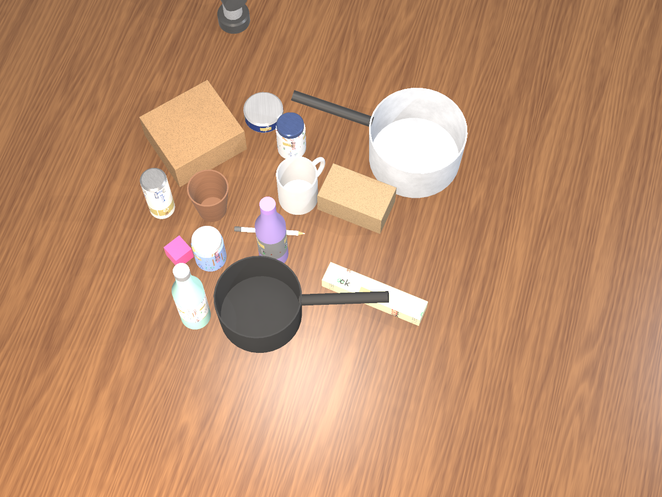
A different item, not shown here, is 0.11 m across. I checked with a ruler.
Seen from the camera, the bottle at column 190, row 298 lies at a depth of 2.07 m.
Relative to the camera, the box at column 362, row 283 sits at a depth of 2.21 m.
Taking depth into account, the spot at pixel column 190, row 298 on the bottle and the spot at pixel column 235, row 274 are 0.16 m apart.
